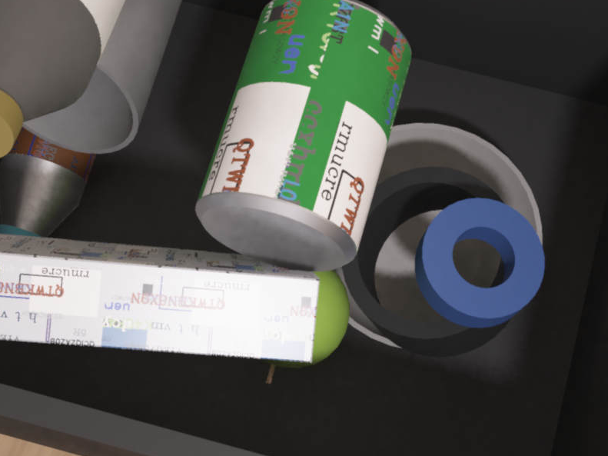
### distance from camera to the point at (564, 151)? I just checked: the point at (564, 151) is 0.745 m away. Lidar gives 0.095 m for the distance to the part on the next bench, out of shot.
0.745 m

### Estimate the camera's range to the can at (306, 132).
0.519 m

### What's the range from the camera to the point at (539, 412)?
0.703 m

